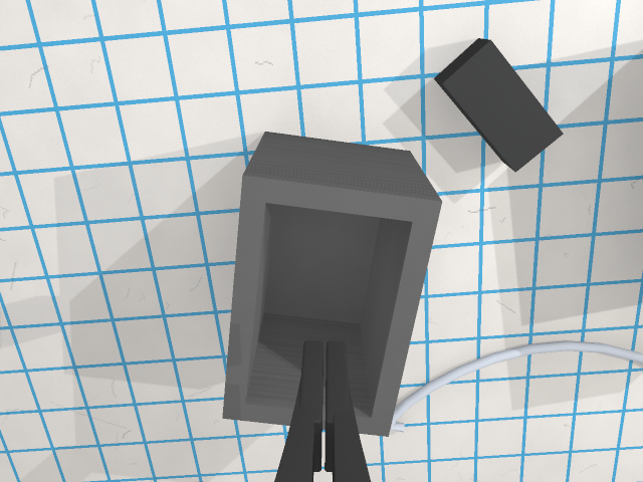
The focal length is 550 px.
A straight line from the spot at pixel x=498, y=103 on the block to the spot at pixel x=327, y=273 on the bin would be 4.1 inches long.
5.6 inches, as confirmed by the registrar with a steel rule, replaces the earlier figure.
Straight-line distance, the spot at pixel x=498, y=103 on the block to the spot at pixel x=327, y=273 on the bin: 5.6 inches.
